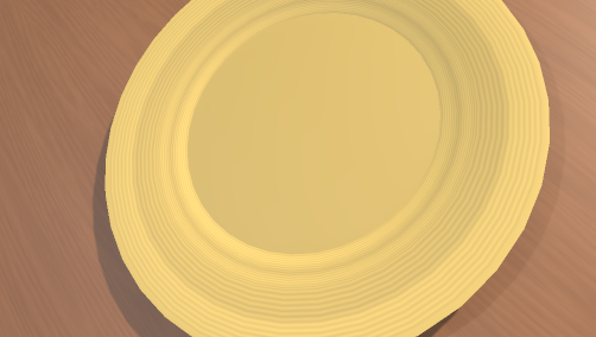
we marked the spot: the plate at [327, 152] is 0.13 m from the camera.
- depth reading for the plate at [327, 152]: 0.13 m
